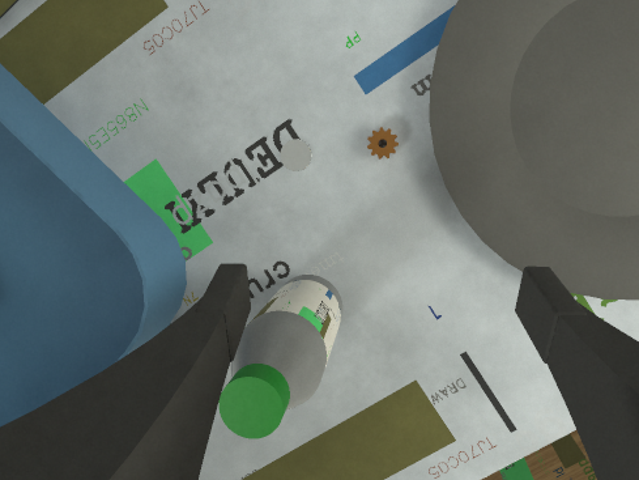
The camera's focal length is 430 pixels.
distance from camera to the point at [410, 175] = 304 mm
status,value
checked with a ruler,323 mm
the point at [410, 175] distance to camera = 323 mm
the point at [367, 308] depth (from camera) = 348 mm
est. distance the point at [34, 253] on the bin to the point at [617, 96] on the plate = 476 mm
